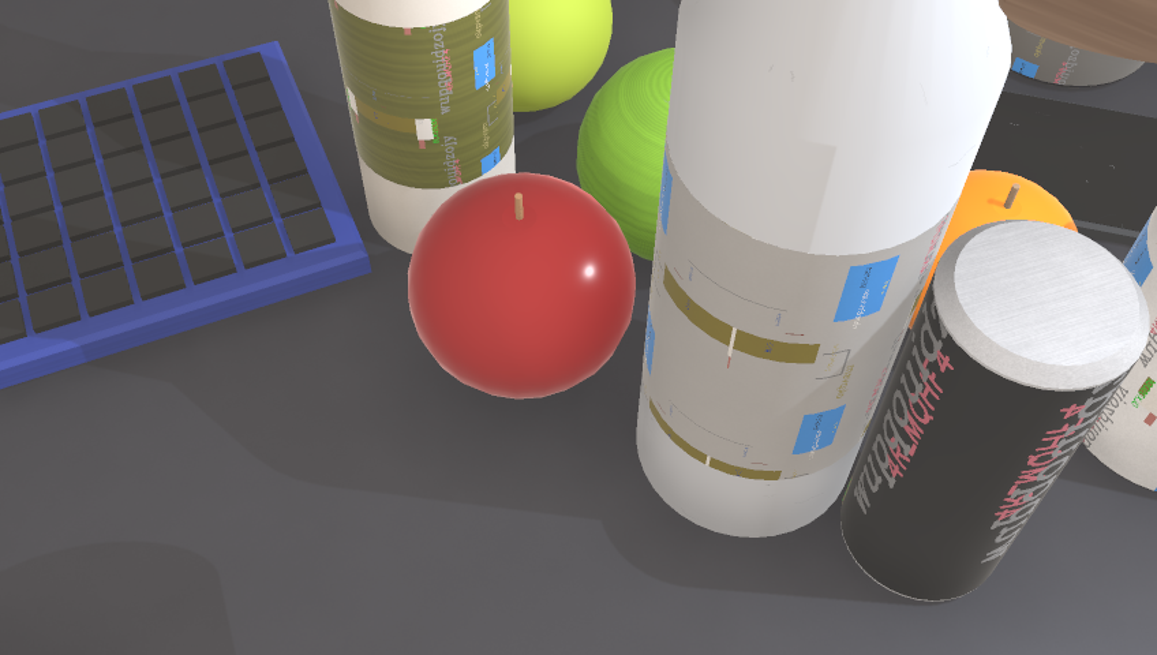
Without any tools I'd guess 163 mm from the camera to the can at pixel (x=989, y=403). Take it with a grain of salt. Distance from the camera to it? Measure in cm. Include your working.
Actual size ≈ 5.2 cm
Edges: (902, 354), (1064, 465)
Size in the image = √((1064 − 902)² + (465 − 354)²) = 196 px
Focal length ≈ 1220 px
Distance from the camera = focal length × actual size ÷ size in the image = 1220 × 5.2 ÷ 196 = 32.4 cm
